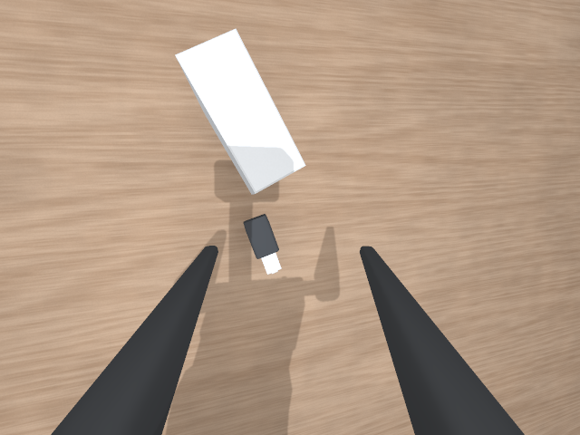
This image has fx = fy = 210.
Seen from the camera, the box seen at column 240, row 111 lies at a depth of 91 mm.
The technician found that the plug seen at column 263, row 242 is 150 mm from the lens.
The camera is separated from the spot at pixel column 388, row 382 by 203 mm.
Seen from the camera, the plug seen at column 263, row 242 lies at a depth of 150 mm.
